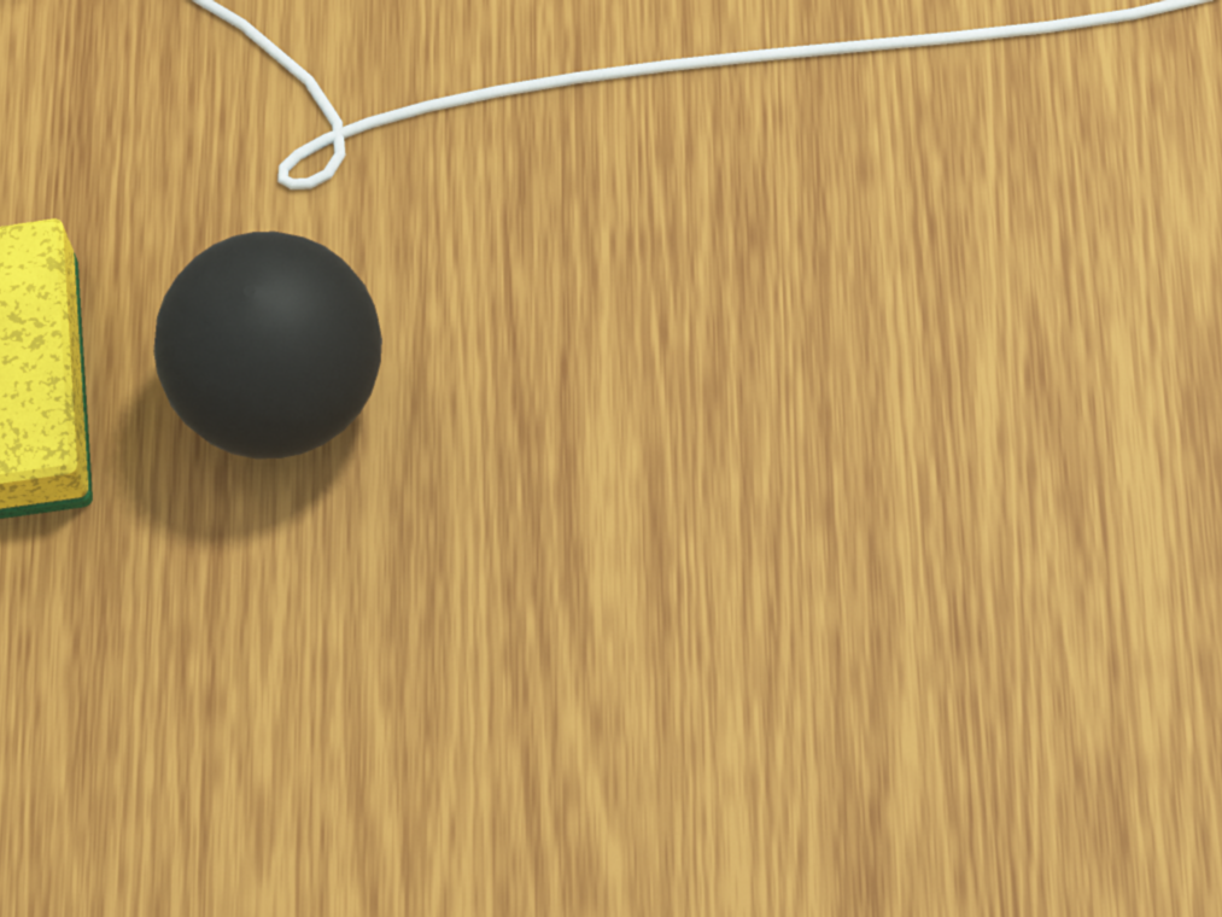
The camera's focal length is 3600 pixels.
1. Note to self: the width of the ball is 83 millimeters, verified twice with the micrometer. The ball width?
83 millimeters.
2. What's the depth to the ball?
1296 millimeters.
